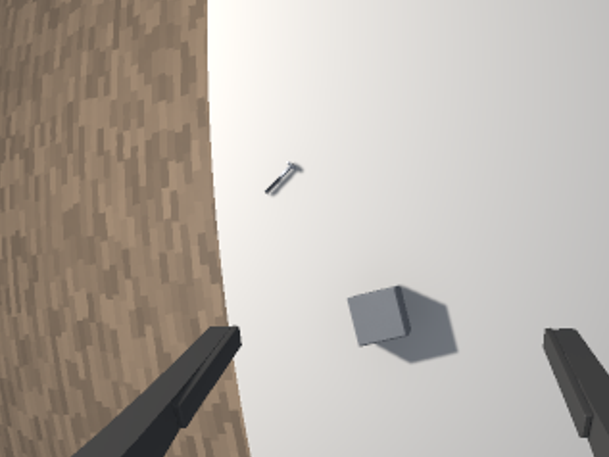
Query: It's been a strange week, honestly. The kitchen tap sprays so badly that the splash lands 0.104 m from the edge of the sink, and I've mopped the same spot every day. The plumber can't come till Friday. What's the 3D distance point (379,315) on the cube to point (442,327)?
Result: 0.048 m
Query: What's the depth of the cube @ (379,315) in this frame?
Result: The camera is 0.304 m from the cube @ (379,315).
